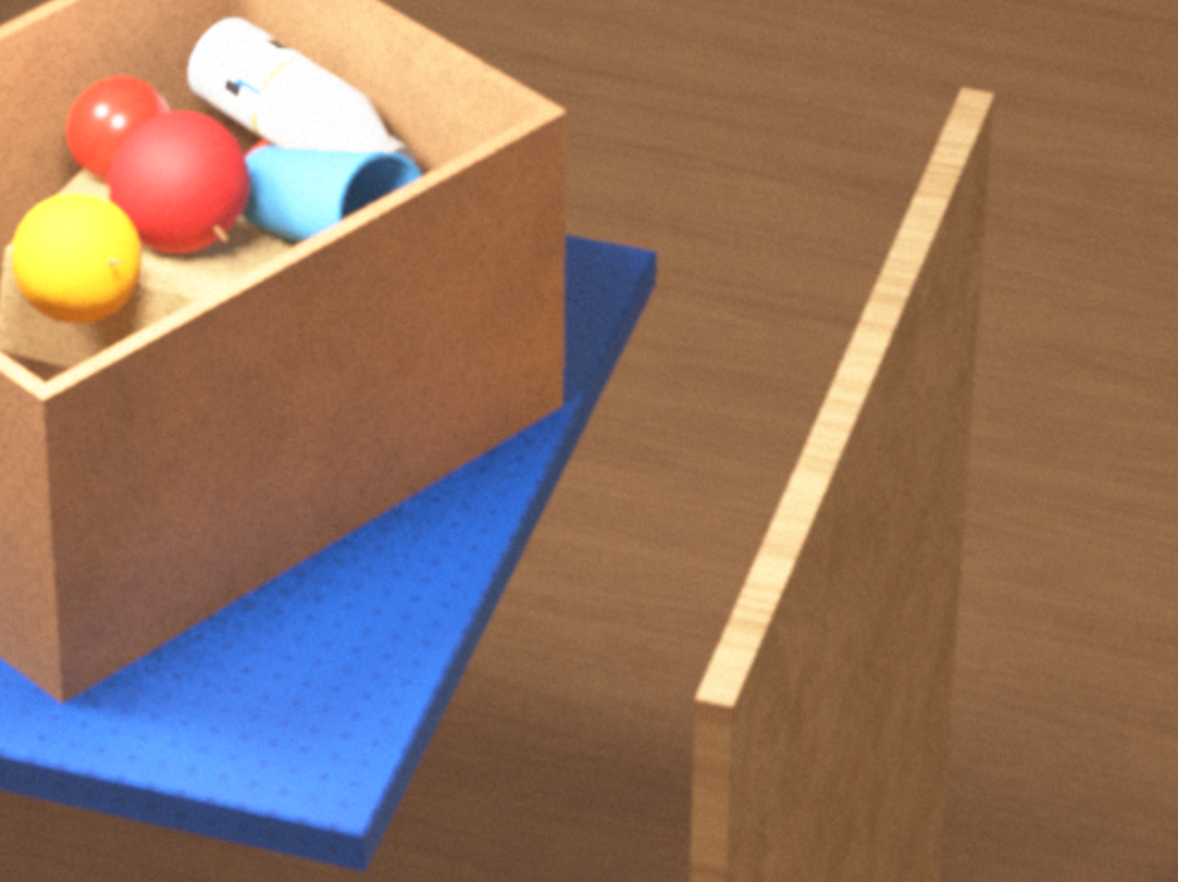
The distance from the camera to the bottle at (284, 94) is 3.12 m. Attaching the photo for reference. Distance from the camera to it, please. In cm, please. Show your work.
Depth ~ 312.0 cm, as given
There's nothing to calculate: the depth is 312.0 cm.
